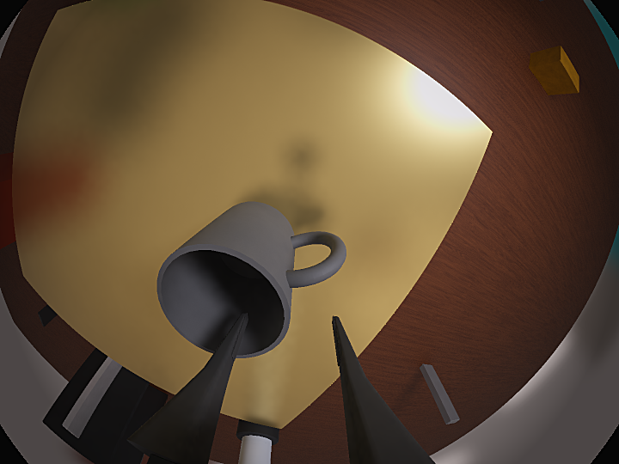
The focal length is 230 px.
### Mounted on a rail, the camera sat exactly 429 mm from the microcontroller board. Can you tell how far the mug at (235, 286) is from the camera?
About 189 mm.

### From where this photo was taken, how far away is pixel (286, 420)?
About 316 mm.

